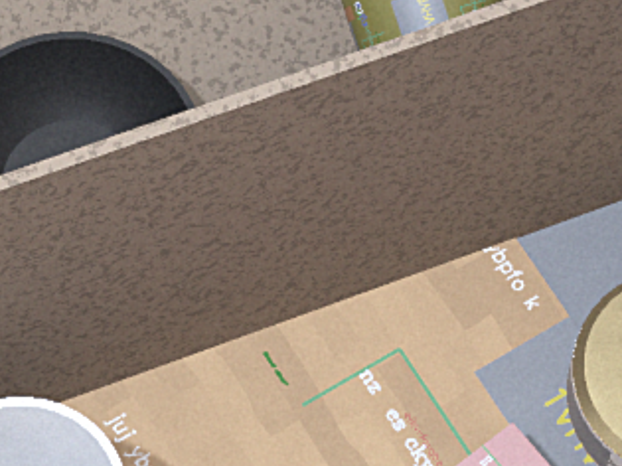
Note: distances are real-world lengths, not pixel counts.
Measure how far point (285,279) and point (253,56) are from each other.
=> Measured in 3D, the distance from point (285,279) to point (253,56) is 0.4 feet.
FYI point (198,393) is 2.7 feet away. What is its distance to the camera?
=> The distance from the camera to point (198,393) is 2.7 feet.
